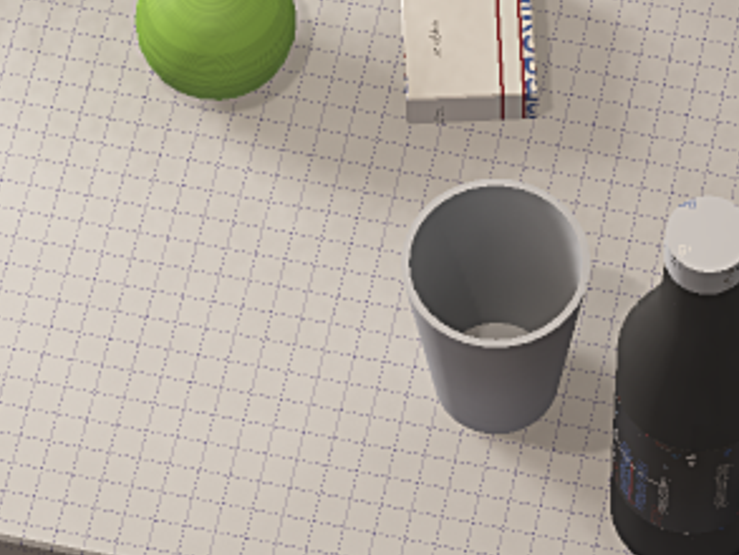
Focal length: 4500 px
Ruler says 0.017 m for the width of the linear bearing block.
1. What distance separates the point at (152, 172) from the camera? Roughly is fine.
roughly 1.9 m
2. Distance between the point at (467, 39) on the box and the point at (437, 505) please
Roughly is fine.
roughly 0.2 m
